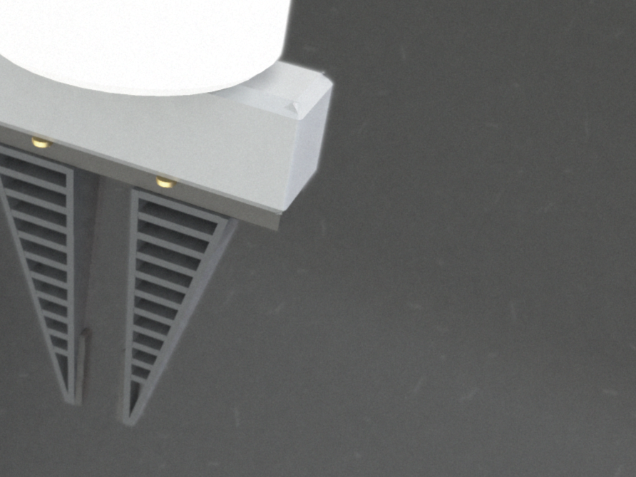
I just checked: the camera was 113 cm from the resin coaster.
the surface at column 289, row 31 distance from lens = 136 cm
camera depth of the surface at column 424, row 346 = 128 cm
